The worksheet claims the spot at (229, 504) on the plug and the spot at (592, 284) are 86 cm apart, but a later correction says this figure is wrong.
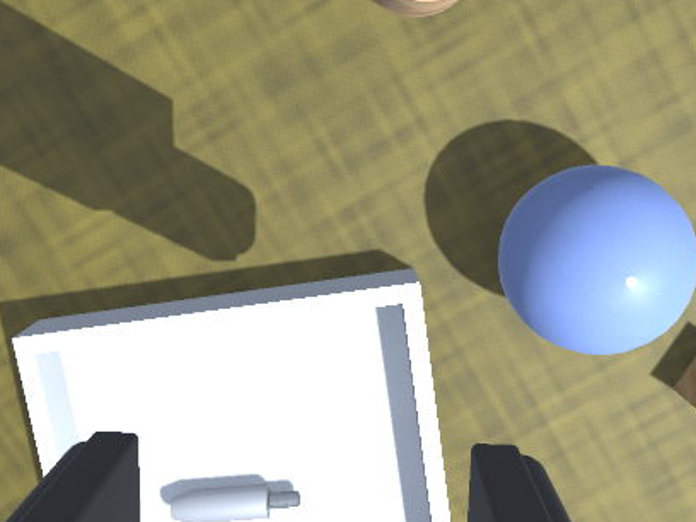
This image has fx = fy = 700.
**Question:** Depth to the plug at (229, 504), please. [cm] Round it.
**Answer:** approximately 25 cm

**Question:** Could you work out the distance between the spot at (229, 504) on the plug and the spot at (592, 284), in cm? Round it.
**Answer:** approximately 14 cm

